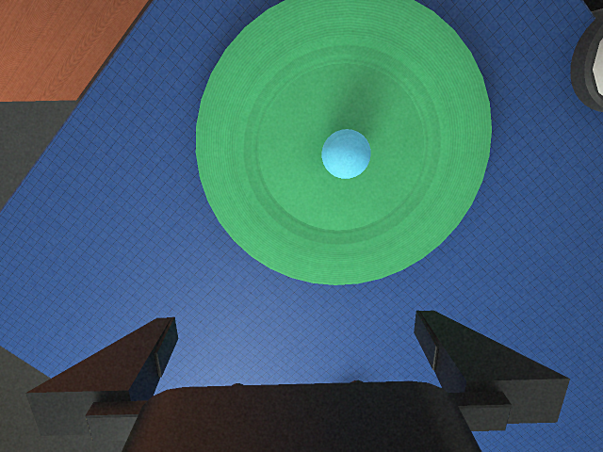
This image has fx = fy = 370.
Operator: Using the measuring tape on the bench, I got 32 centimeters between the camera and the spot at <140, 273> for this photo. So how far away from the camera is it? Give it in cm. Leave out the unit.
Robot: 32
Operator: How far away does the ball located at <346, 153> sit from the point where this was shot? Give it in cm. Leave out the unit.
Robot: 25.2
